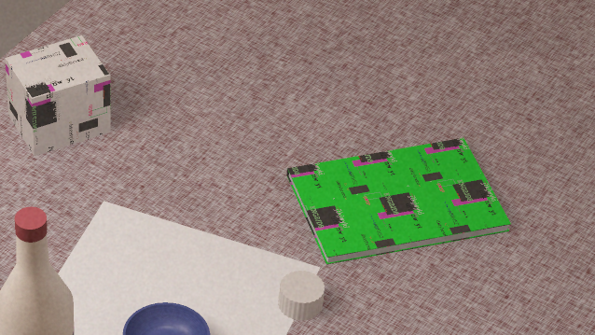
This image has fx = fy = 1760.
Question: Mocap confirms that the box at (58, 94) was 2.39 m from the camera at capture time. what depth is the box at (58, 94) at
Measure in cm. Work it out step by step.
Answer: Distance from the camera ≈ 239.0 cm (given)
Answer: 239.0 cm
